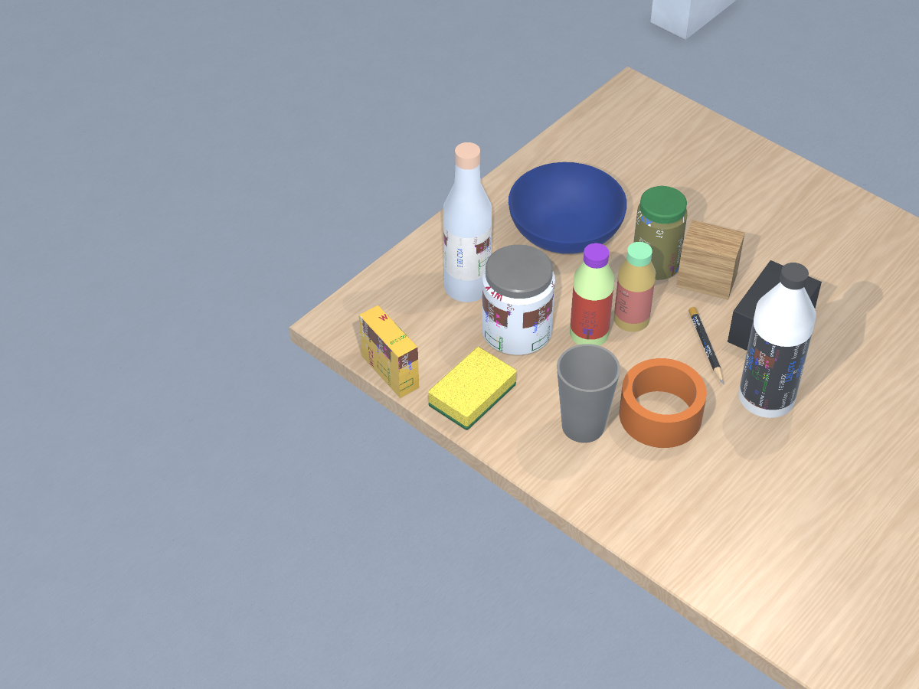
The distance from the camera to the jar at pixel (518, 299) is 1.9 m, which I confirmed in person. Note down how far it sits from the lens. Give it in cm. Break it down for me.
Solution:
Depth = 190.0 cm (given)
There's nothing to calculate: the depth is 190.0 cm.
